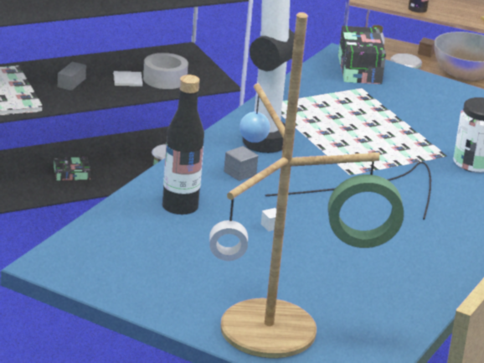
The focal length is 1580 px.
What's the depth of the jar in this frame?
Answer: approx. 2.79 meters
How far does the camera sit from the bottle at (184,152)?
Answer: approx. 2.53 meters
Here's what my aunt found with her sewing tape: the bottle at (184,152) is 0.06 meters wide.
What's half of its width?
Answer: 0.03 meters
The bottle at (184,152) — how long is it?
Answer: approx. 0.25 meters
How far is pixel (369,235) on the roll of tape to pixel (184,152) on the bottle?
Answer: approx. 0.45 meters
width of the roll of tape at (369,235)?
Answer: approx. 0.11 meters
